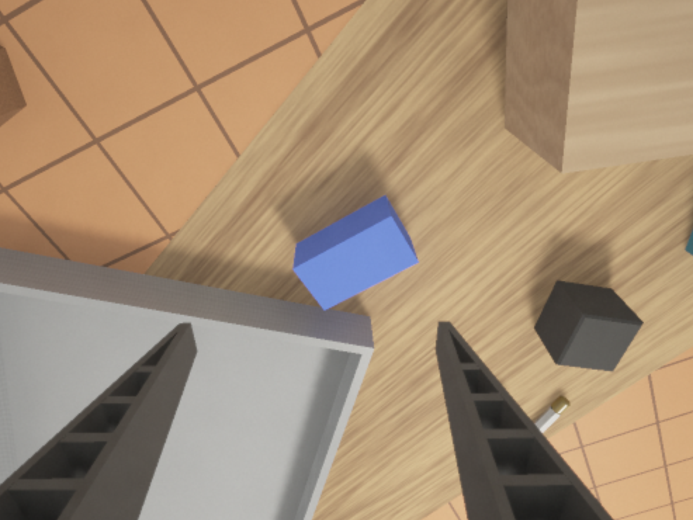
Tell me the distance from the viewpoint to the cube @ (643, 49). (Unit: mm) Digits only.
140
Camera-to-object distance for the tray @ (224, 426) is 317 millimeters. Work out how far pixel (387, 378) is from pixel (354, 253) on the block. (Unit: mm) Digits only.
114
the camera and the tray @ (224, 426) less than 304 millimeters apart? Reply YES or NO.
NO
